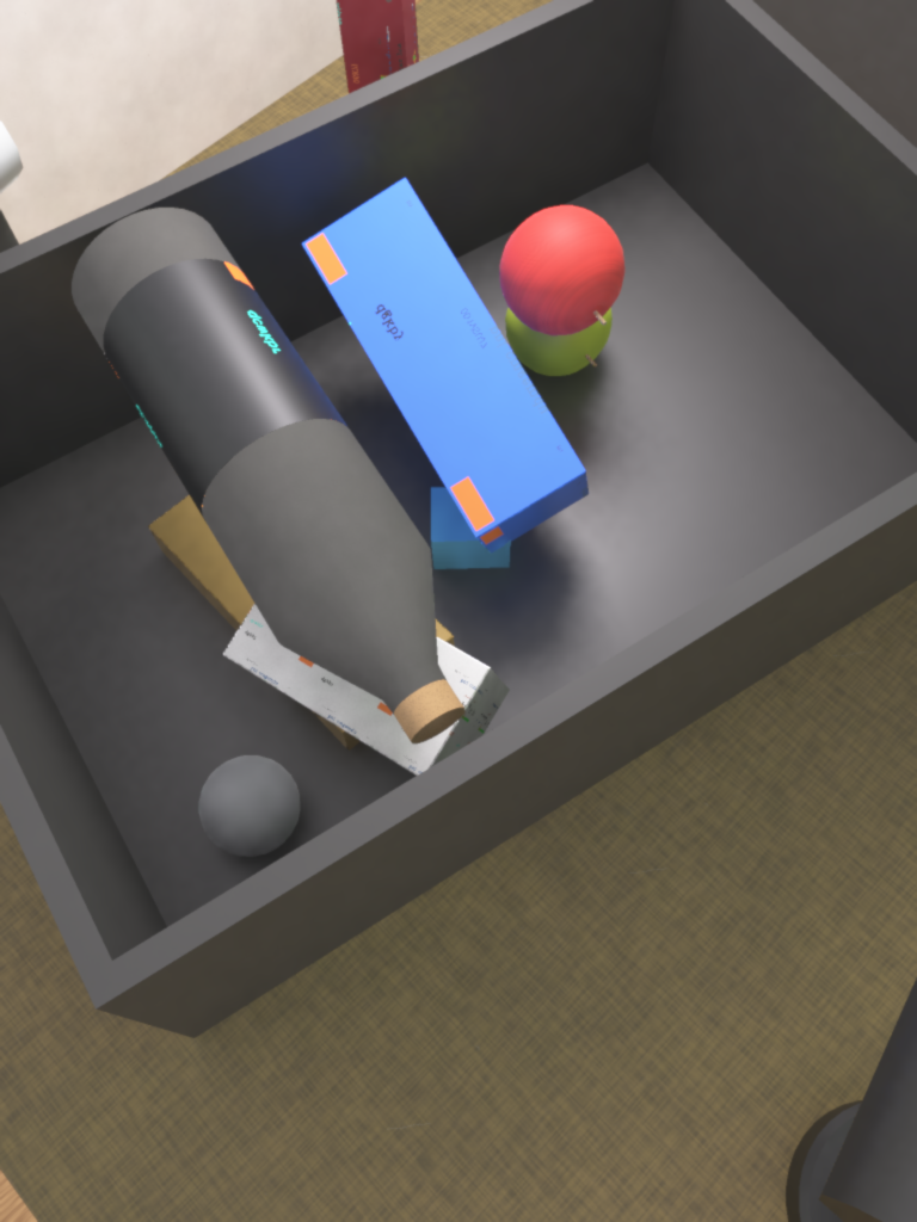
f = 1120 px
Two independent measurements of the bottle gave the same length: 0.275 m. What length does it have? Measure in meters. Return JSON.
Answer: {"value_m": 0.275}
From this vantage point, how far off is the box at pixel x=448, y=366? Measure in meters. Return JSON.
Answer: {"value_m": 0.561}
